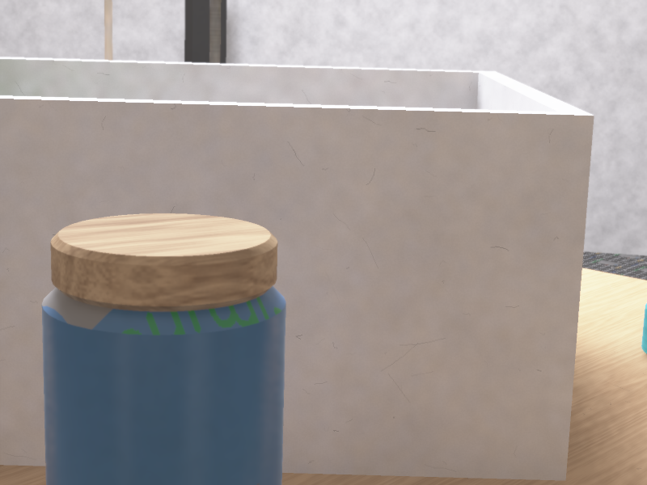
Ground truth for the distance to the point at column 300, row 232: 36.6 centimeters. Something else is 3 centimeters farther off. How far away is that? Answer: 39.6 centimeters
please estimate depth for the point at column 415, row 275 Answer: around 36.9 centimeters
